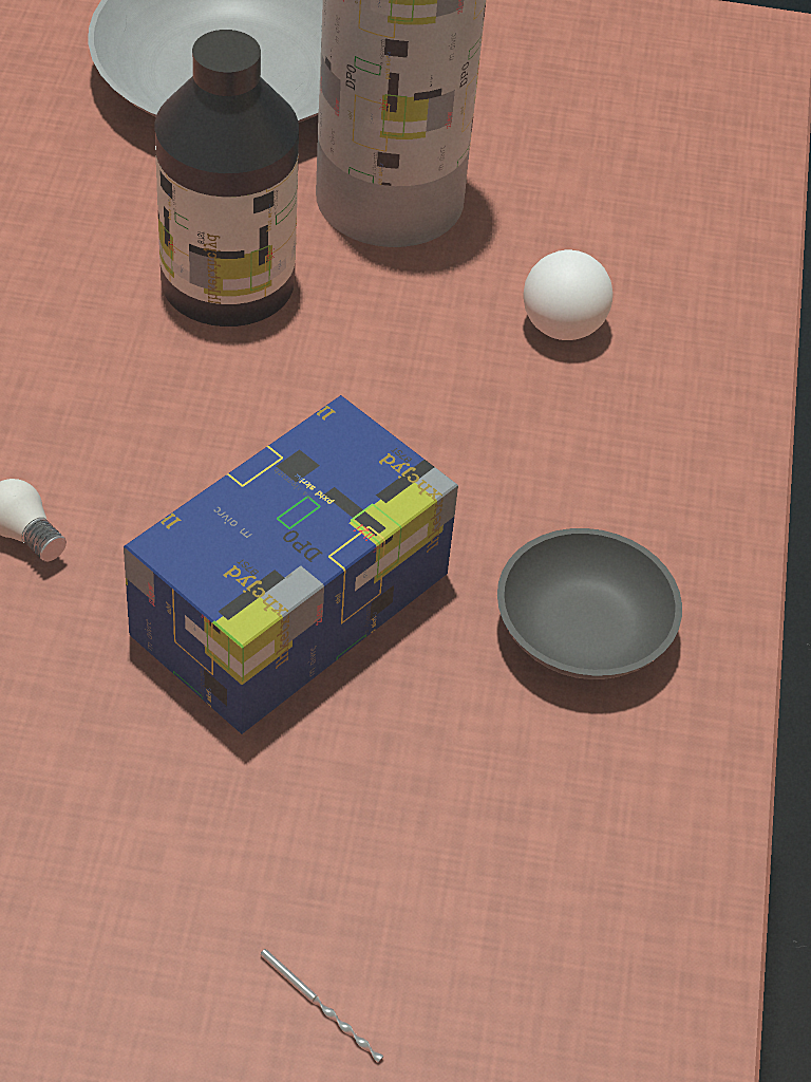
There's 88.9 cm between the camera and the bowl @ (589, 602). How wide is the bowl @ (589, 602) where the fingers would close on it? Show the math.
Distance from the camera = 88.9 cm (given)
Opposite edges: (498, 603), (681, 603)
Span in the image = 681 - 498 = 183 px
Focal length ≈ 2100 px
True span = distance from the camera · span in the image / focal length = 88.9 · 183 / 2100 = 7.7 cm
